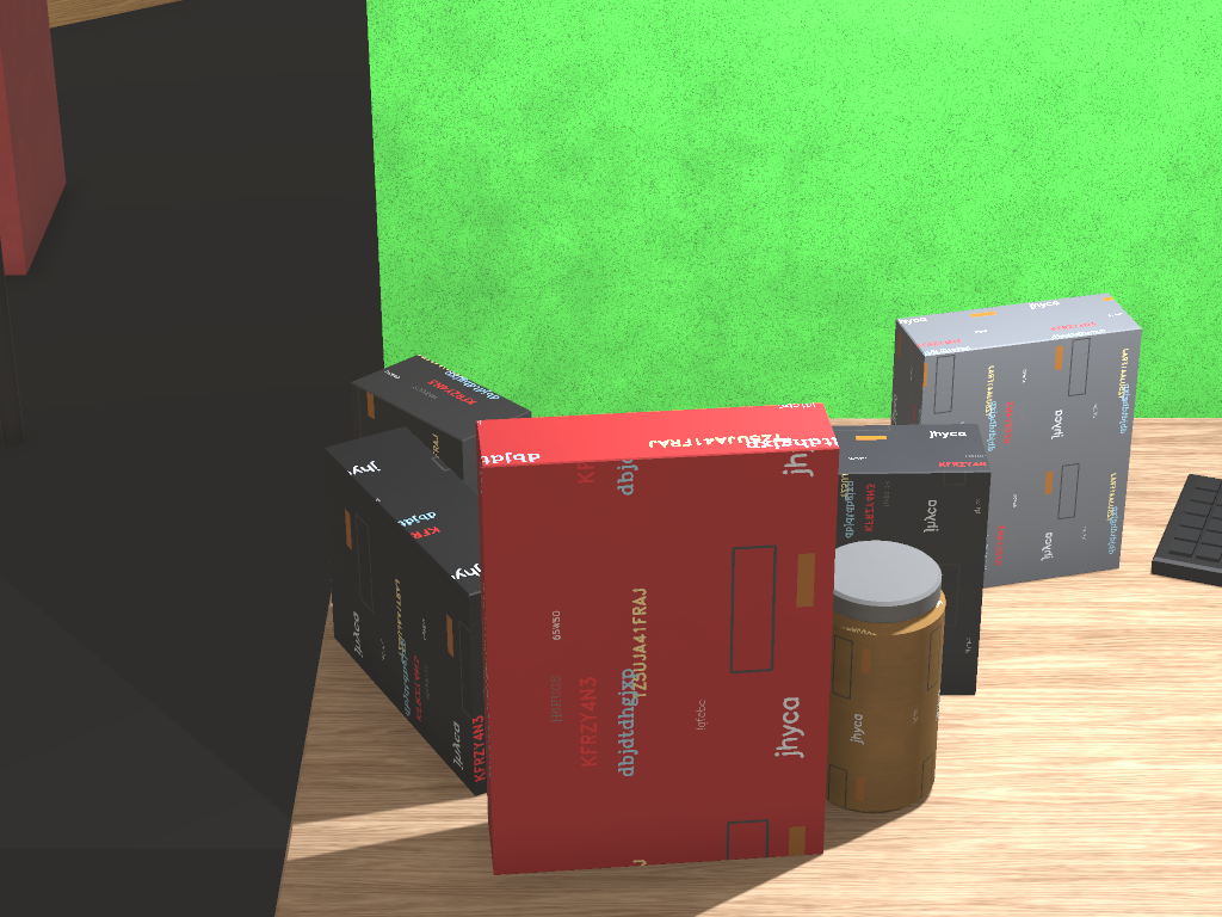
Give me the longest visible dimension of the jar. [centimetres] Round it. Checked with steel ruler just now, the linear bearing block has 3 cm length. 17
